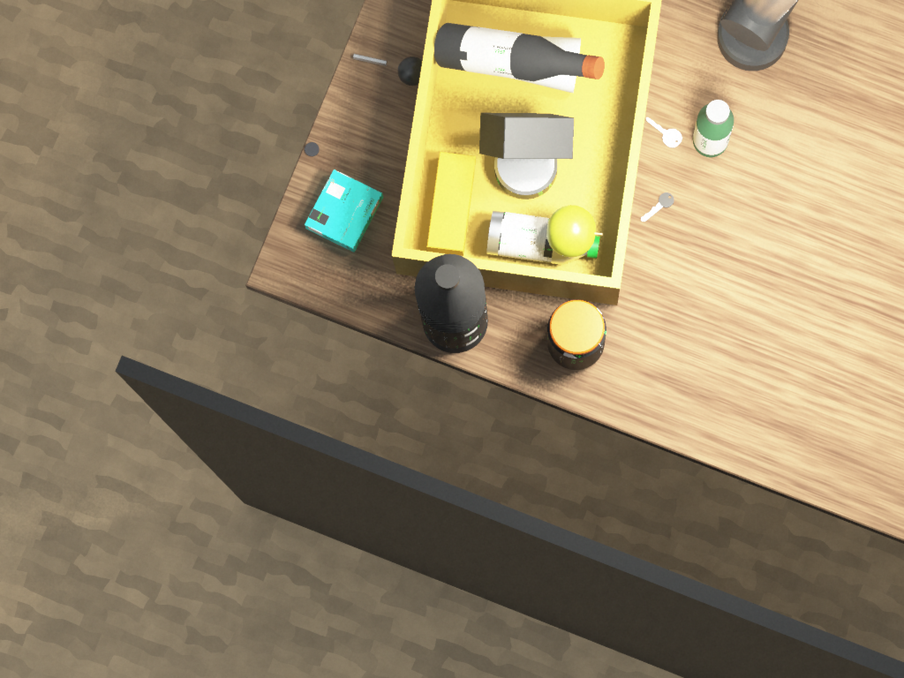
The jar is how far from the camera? 11.5 feet
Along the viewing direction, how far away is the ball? 12 feet
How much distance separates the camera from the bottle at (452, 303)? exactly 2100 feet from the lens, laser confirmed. Roughly 11.1 feet. The 2100 feet figure must have the wrong number or unit.
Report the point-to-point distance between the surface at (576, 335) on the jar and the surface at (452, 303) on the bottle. 0.7 feet
